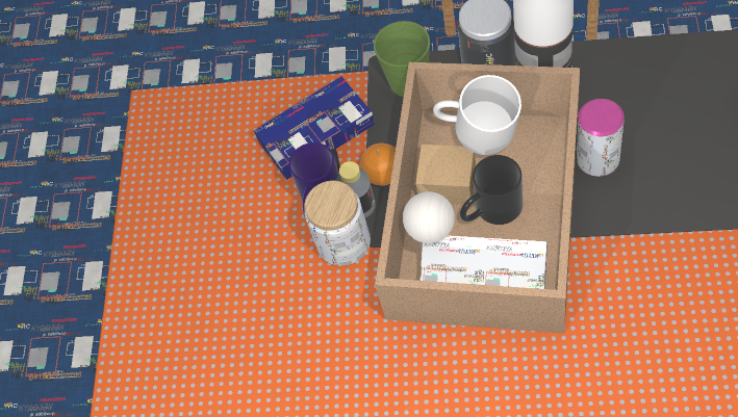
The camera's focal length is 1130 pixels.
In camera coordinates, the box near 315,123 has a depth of 1.8 meters.
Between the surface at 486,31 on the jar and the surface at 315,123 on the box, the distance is 0.31 meters.
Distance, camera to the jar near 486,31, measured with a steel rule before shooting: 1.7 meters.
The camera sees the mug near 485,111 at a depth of 1.71 meters.
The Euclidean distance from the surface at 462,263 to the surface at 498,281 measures 0.06 meters.
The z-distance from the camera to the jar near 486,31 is 1.7 meters.
